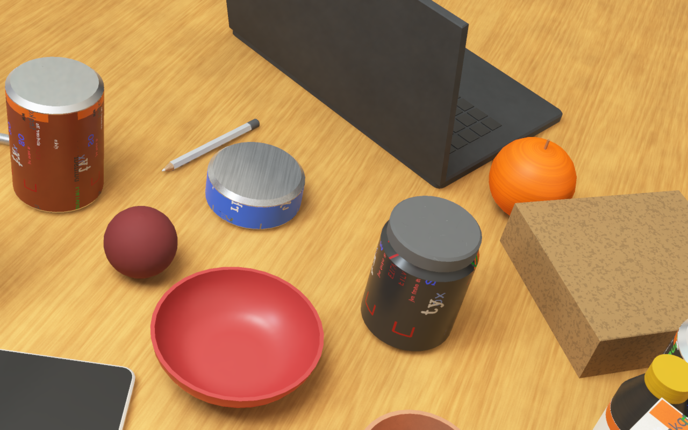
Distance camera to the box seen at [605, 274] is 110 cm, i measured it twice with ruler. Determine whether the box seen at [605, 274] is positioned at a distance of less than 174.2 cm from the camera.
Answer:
yes
